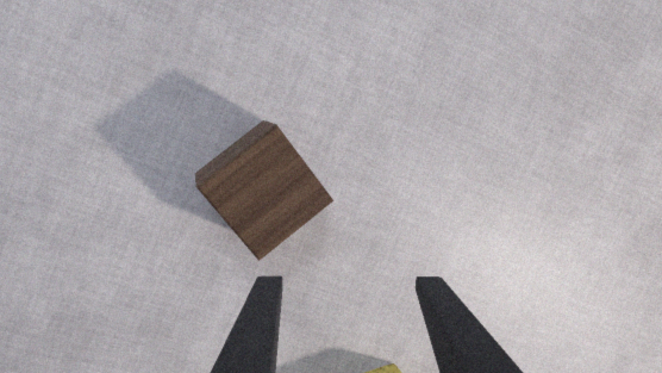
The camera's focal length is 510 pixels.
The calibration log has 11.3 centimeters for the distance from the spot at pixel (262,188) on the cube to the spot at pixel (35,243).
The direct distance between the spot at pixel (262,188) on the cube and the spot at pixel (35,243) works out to 11.3 centimeters.
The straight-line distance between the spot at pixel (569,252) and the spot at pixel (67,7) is 30.3 centimeters.
